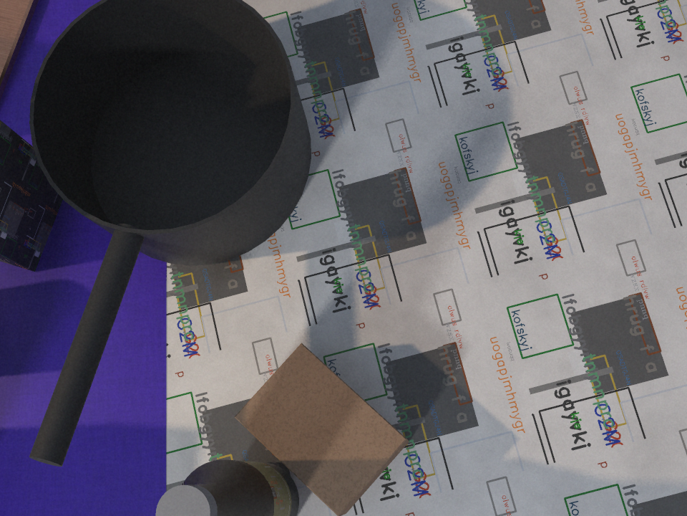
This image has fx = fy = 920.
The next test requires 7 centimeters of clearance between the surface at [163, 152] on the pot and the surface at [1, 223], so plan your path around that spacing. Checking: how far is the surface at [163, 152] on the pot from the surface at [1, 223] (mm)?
They're about 151 millimetres apart.
